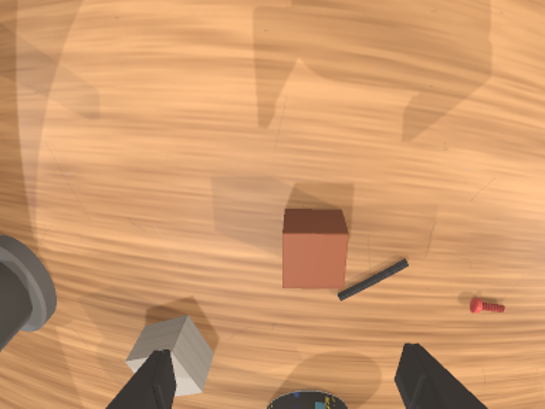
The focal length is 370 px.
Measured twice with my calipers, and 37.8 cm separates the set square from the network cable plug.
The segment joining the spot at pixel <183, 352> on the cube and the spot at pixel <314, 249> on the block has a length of 12 cm.
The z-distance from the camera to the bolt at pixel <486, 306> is 23 cm.
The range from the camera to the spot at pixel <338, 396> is 28.1 cm.
